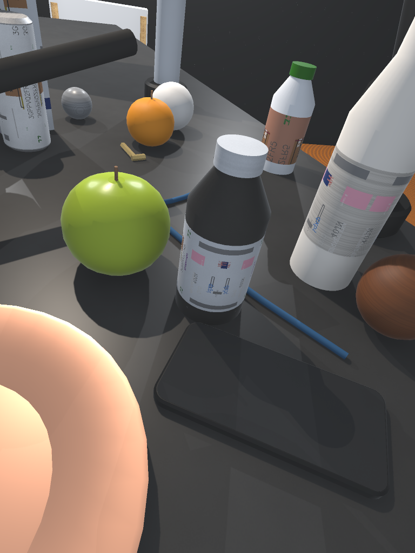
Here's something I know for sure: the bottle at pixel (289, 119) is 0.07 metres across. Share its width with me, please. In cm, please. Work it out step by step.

Real size ~ 7.0 cm (given)
So the width is 7.0 cm.
